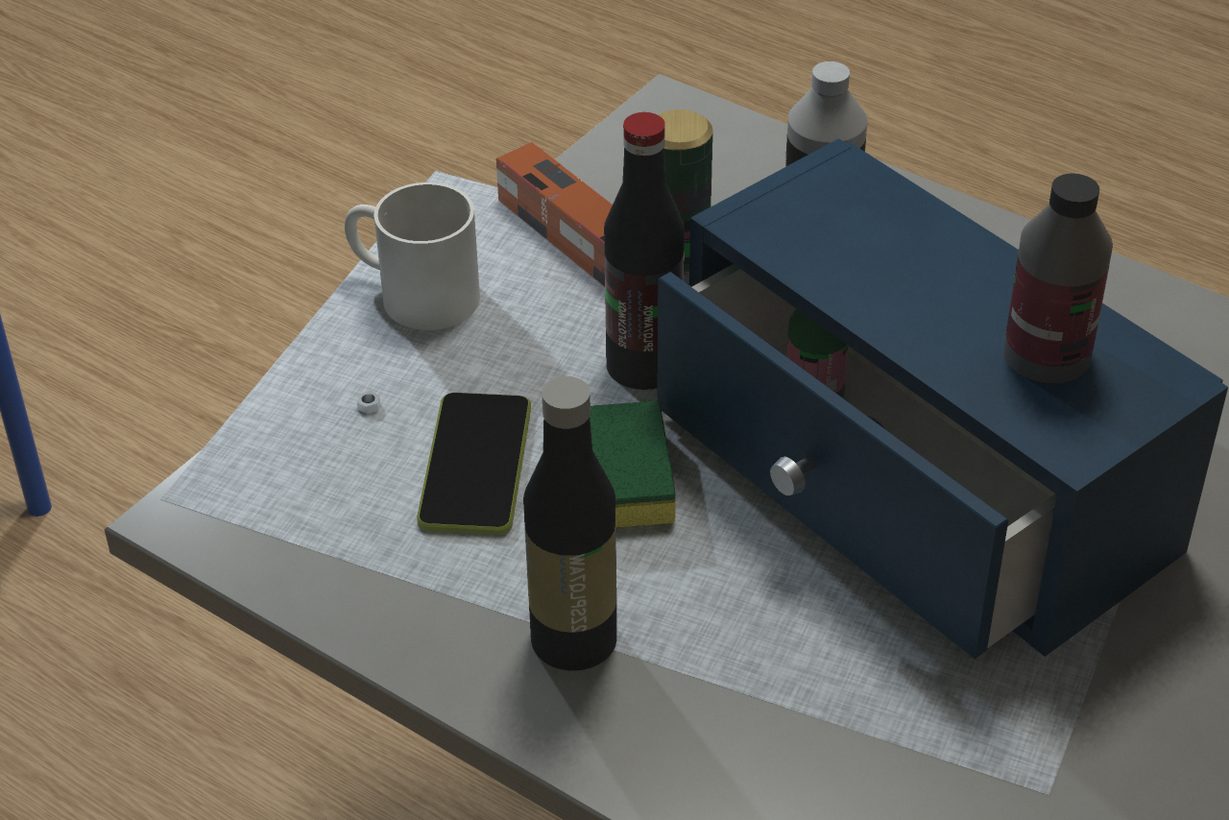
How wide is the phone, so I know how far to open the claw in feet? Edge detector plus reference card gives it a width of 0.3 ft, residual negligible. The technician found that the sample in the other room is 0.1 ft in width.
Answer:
0.3 ft
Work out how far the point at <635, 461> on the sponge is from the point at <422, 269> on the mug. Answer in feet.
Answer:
1.1 ft
